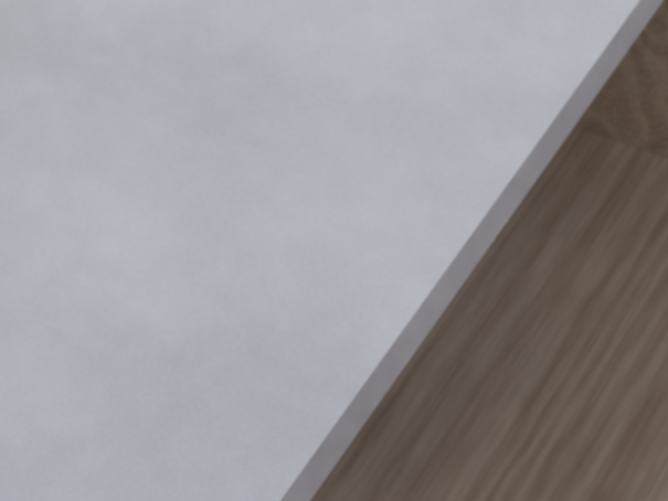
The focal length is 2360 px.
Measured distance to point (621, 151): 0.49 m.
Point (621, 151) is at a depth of 0.49 m.
